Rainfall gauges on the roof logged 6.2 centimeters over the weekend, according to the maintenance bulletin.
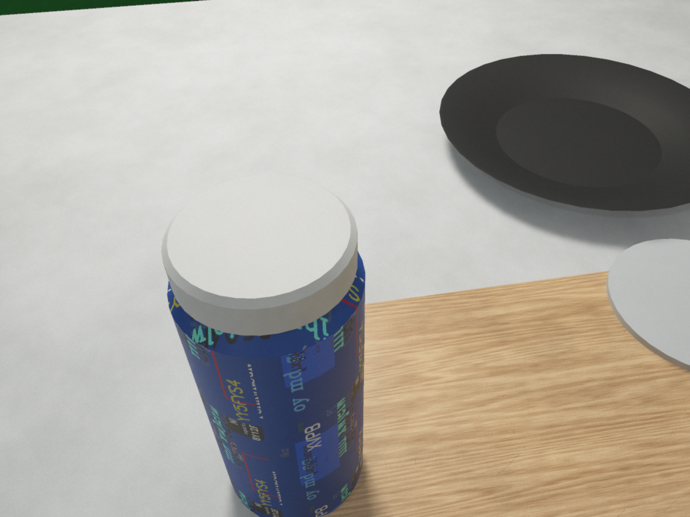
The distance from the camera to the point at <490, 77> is 49.4 centimeters.
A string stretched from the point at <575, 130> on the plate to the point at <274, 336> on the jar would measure 37.9 centimeters.
